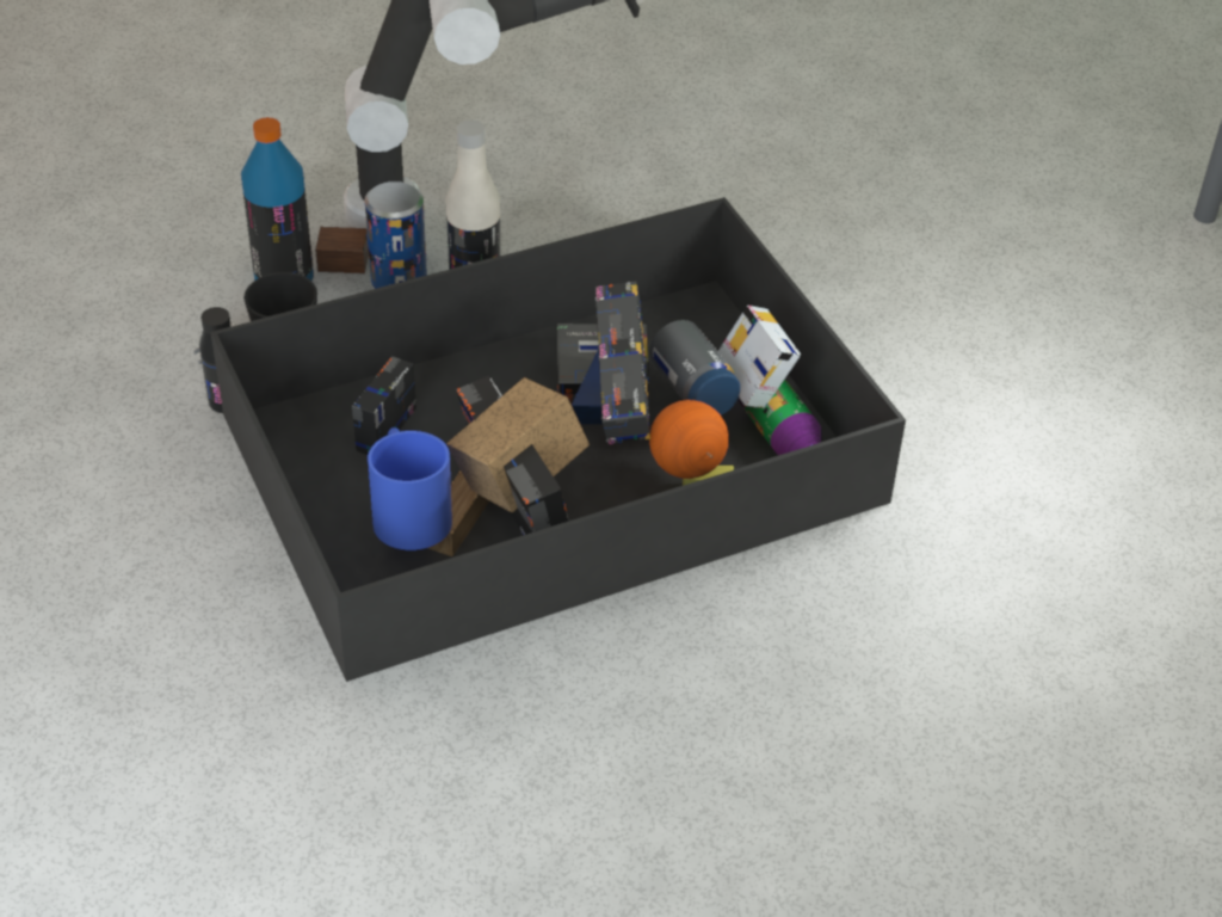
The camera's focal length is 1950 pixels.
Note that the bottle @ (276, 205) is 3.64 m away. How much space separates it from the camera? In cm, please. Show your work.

Depth ≈ 364.0 cm (from the question)
There's nothing to calculate: the depth is 364.0 cm.
